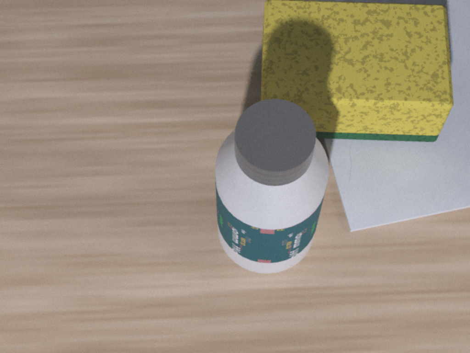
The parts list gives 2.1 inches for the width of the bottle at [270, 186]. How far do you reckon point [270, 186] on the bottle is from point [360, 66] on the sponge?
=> 4.8 inches
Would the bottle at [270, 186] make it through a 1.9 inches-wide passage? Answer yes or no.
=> No
